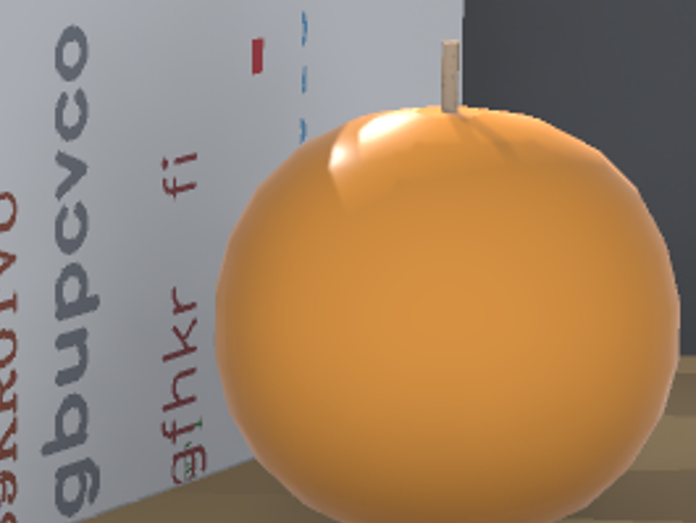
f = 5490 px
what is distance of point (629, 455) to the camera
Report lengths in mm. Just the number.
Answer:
790
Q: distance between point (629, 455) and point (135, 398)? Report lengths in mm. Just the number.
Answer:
77
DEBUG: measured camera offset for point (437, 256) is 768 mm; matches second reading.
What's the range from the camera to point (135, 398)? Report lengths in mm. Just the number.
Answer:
818
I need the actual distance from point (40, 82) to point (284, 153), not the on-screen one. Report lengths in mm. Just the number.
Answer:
69
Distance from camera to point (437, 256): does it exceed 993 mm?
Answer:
Nope
